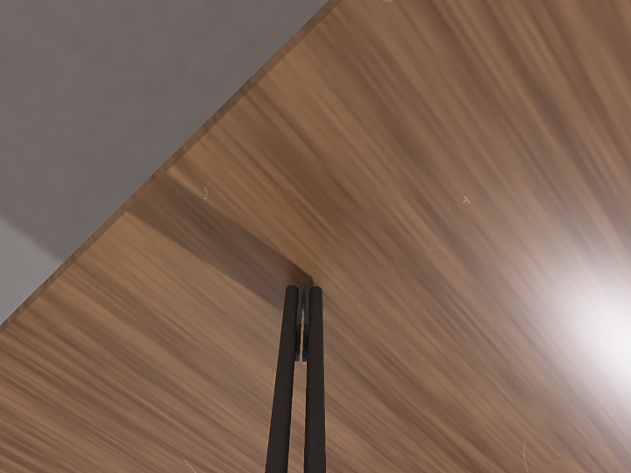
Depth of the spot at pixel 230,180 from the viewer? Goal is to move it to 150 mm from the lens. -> Roughly 111 mm from the viewpoint.
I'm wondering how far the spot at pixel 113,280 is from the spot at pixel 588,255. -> It's about 138 mm.
